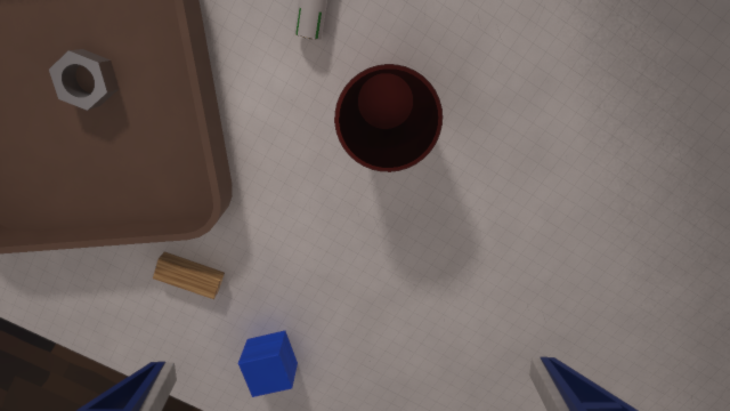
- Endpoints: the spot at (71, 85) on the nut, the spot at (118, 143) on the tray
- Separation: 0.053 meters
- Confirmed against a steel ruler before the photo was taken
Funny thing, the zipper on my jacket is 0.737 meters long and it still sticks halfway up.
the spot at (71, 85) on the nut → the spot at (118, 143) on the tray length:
0.053 meters
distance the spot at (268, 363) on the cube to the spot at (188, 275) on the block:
0.101 meters
